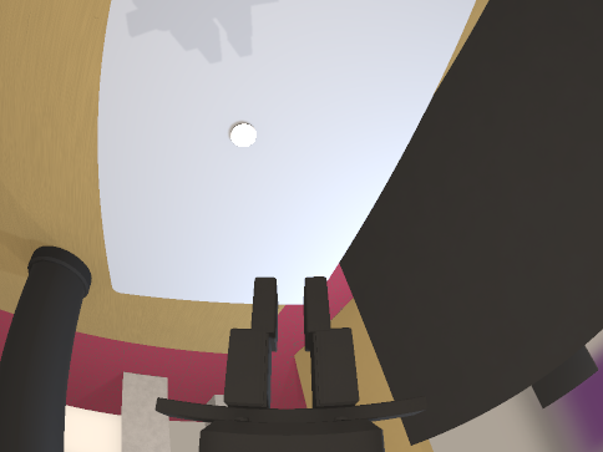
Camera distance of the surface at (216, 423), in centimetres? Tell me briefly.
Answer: Depth: 8.4 cm.
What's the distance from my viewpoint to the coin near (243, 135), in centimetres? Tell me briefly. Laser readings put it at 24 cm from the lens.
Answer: Based on your figure, 24 cm.
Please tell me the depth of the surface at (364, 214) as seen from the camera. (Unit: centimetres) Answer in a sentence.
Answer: It's 34.4 cm away.
